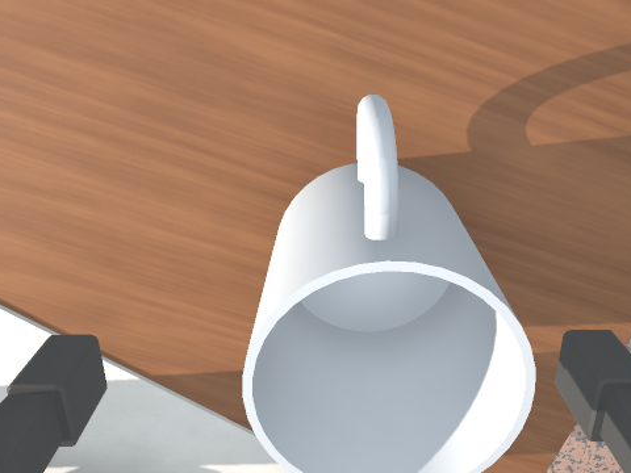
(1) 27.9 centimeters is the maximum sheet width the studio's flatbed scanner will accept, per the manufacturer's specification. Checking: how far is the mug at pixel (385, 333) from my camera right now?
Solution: 27.2 centimeters
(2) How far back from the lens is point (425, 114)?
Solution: 23.9 centimeters
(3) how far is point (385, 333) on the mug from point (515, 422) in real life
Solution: 10.6 centimeters
